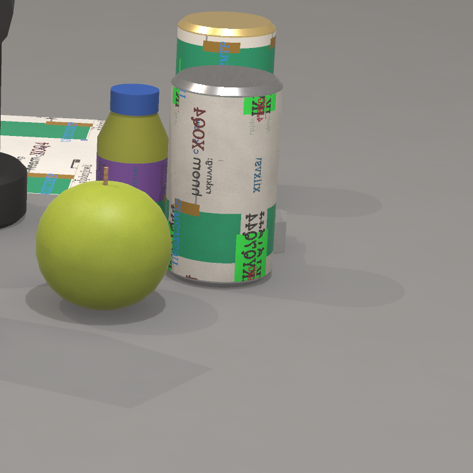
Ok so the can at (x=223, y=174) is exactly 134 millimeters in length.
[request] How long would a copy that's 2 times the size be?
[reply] That comes to 268 millimeters.
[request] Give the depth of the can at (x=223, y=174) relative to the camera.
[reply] 1141 millimeters.
